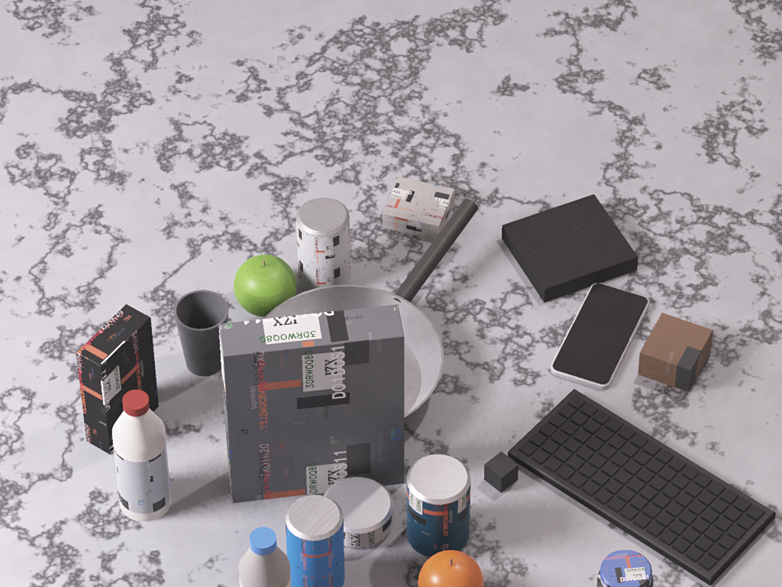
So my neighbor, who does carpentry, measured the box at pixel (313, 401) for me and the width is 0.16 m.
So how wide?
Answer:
No need to estimate: it's 0.16 m.
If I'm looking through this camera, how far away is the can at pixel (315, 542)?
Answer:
The depth is 2.72 m.
